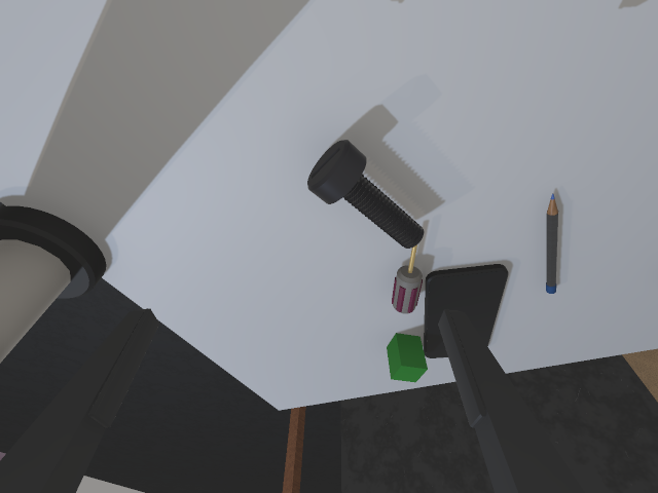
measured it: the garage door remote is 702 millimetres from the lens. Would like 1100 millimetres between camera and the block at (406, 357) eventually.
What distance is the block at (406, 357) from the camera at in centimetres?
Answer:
about 31.8 cm
